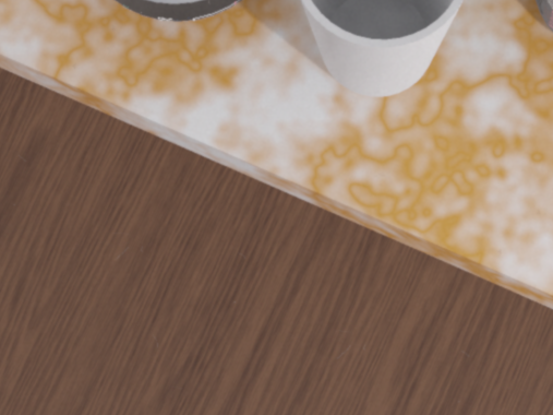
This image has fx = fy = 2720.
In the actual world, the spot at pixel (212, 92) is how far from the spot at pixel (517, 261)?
14.4 cm
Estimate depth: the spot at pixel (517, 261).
110.5 cm
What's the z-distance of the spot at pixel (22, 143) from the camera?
179.5 cm
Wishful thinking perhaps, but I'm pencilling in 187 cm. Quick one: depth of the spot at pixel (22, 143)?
179.5 cm
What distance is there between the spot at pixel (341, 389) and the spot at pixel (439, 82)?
65.7 cm
